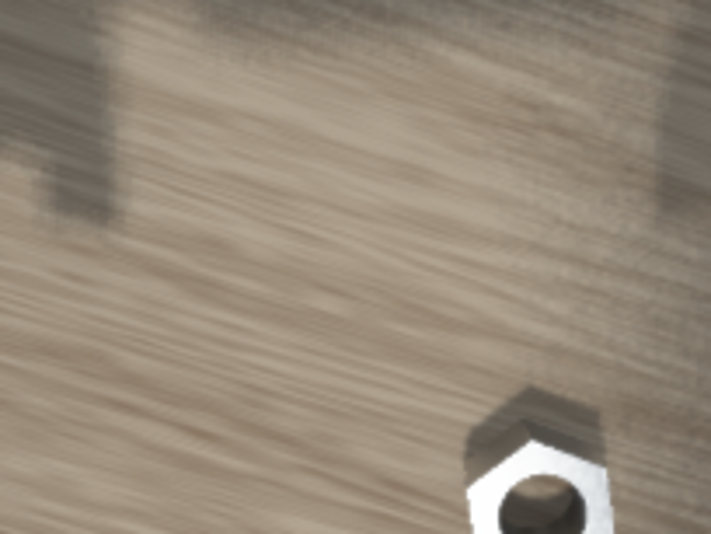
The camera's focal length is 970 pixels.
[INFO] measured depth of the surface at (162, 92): 0.18m
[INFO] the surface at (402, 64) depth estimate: 0.177m
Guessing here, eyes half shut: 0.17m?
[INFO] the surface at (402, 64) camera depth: 0.177m
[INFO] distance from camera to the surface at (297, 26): 0.177m
